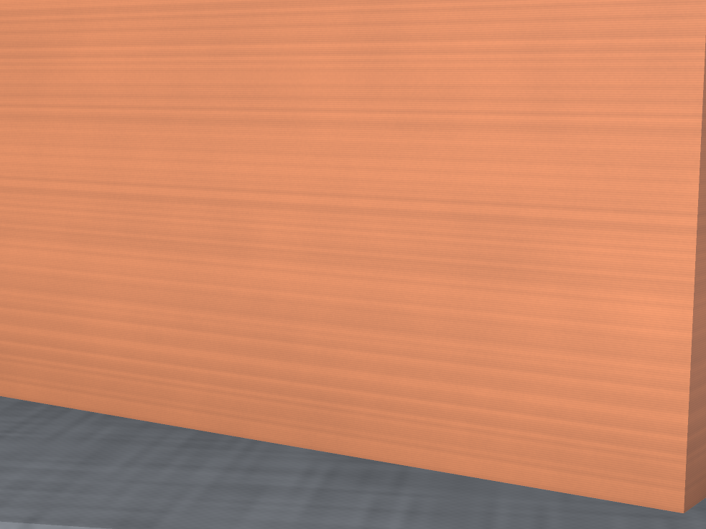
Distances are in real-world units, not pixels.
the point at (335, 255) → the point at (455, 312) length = 4cm
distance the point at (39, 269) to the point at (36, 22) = 7cm
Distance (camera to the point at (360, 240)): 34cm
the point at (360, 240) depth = 34cm
